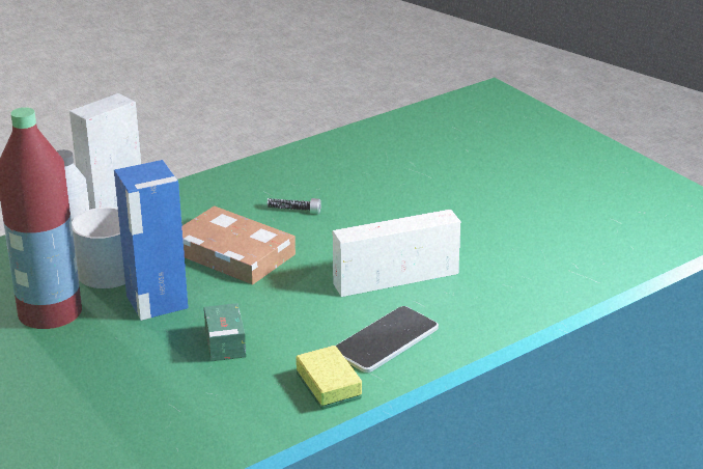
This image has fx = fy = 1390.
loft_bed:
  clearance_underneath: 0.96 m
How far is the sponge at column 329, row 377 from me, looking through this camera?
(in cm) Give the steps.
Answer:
Actual size ≈ 6.3 cm
Edge pixels: (308, 391), (348, 363)
Apparent size = √((348 − 308)² + (391 − 363)²) = 49 px
Depth = focal length × actual size ÷ apparent size = 1390 × 6.3 ÷ 49 = 178.7 cm
